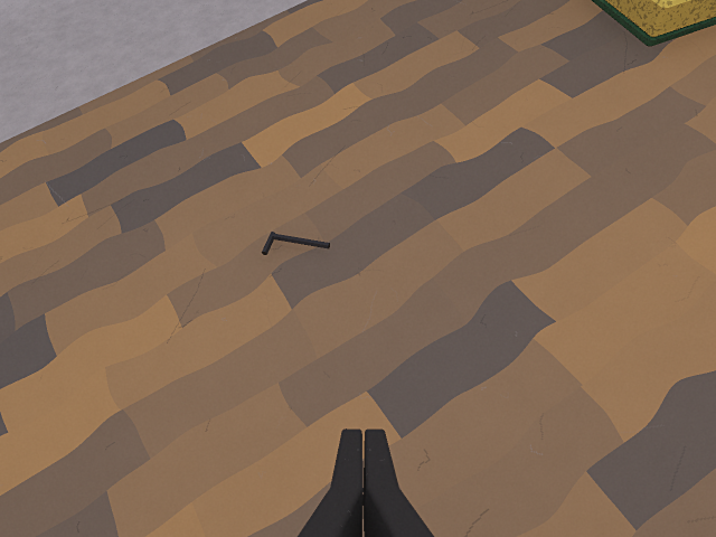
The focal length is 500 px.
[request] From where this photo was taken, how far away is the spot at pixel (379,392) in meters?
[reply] About 0.224 m.
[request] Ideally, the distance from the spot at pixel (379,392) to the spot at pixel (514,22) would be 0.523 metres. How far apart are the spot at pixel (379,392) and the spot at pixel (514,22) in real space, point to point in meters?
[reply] About 0.291 m.
